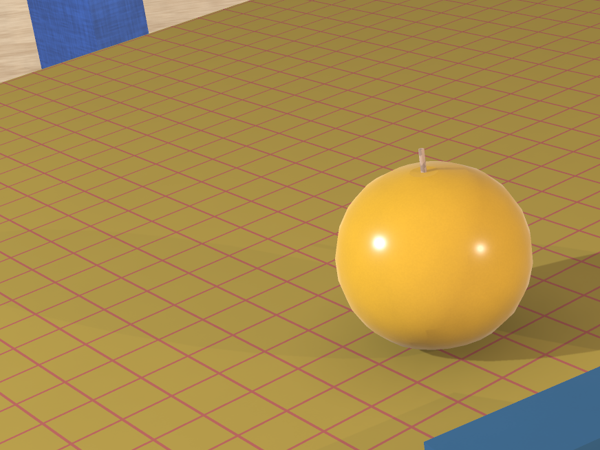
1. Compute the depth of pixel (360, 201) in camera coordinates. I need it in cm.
65 cm.
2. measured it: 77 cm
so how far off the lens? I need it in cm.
77 cm.
